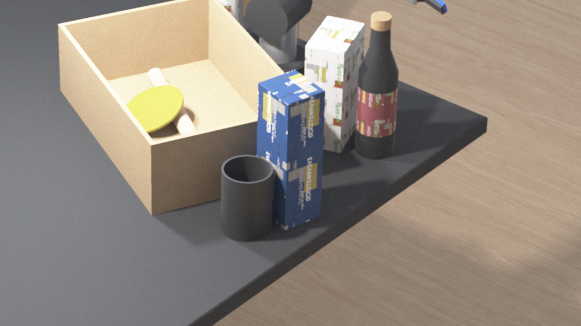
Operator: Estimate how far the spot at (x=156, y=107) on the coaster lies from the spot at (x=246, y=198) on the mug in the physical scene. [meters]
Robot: 0.34
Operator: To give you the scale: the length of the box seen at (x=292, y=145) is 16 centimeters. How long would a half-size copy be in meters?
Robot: 0.08
